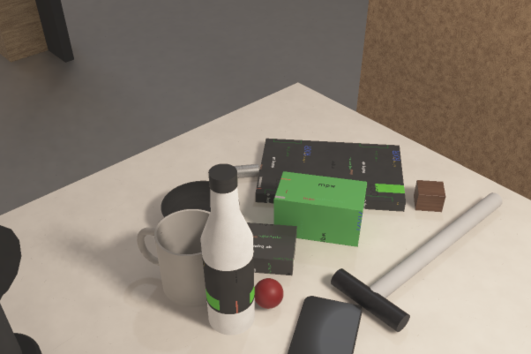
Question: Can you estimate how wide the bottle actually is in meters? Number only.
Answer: 0.056

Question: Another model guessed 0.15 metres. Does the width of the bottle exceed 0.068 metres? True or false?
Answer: false

